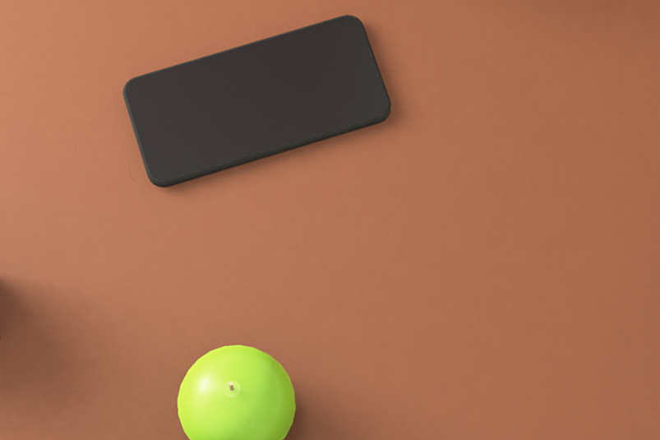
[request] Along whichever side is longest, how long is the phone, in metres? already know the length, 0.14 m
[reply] 0.14 m
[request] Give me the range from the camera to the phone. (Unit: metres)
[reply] 1.07 m
